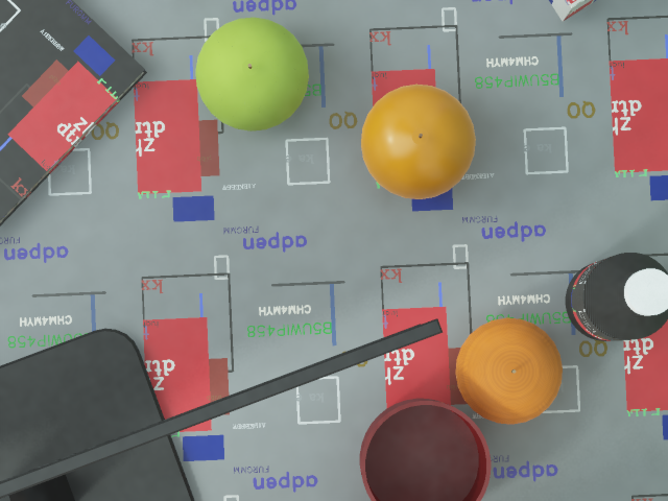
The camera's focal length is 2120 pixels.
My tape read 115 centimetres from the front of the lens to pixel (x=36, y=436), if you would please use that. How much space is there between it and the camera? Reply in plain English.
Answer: Pixel (x=36, y=436) sits 115 centimetres from the camera.
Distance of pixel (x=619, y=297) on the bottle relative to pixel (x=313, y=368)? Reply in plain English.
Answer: From pixel (x=619, y=297) on the bottle to pixel (x=313, y=368) it is 26 centimetres.
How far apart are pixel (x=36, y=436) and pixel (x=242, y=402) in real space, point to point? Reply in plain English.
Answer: The 3D distance between pixel (x=36, y=436) and pixel (x=242, y=402) comes to 37 centimetres.
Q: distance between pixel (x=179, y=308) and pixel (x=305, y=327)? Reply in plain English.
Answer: Straight-line distance, pixel (x=179, y=308) to pixel (x=305, y=327): 7 centimetres.
